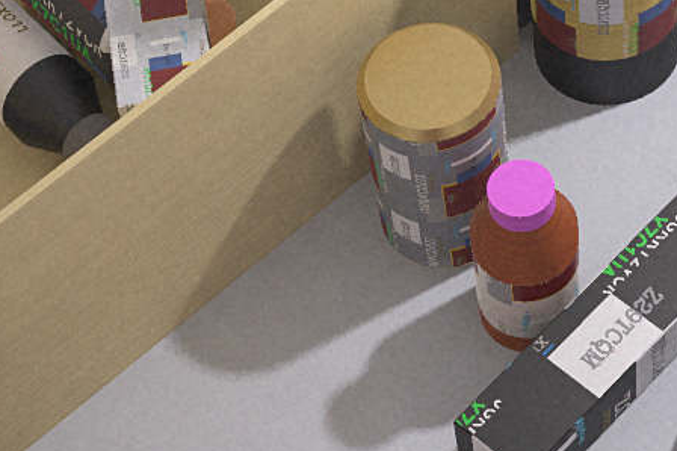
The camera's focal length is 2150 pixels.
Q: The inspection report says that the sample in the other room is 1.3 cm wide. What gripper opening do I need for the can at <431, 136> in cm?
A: 6.4 cm
